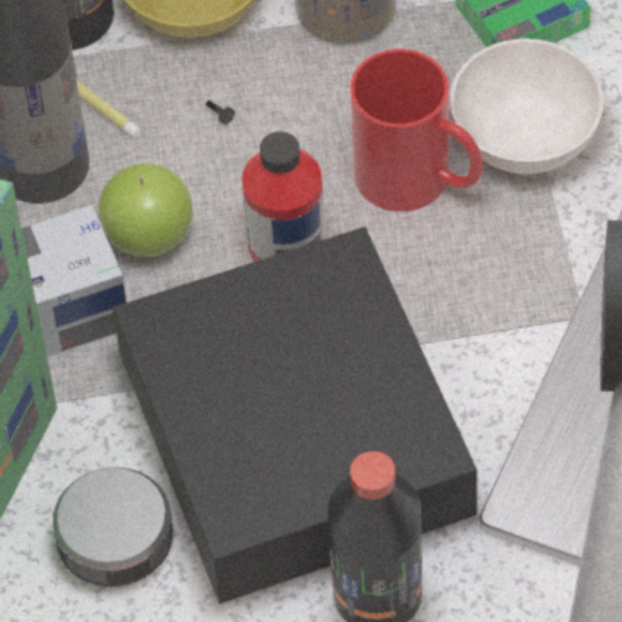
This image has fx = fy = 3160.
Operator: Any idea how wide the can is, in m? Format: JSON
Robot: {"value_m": 0.08}
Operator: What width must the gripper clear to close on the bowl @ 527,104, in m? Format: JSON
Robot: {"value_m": 0.12}
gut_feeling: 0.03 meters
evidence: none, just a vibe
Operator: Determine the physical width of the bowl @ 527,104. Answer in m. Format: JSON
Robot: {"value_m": 0.12}
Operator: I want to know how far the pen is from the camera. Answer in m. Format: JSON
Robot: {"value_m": 2.51}
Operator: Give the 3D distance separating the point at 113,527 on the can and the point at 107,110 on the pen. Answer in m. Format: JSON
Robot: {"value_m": 0.39}
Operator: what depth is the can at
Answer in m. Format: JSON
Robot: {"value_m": 2.28}
